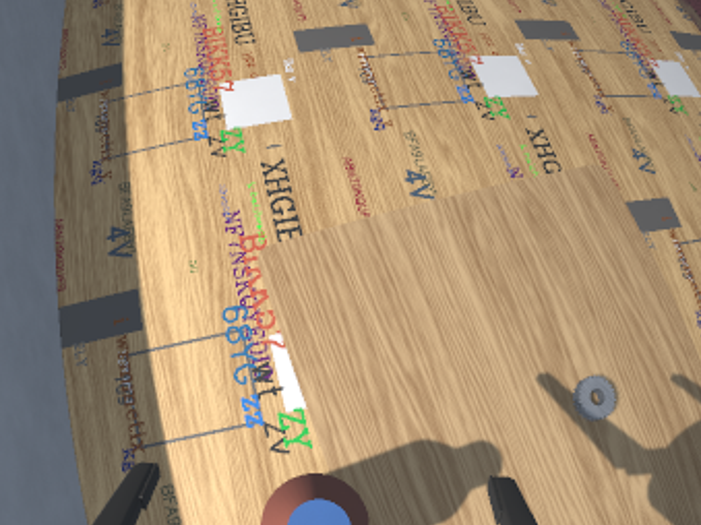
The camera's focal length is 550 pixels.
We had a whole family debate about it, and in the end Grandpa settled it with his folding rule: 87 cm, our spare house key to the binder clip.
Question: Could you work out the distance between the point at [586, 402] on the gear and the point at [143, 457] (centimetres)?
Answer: 35.5 cm

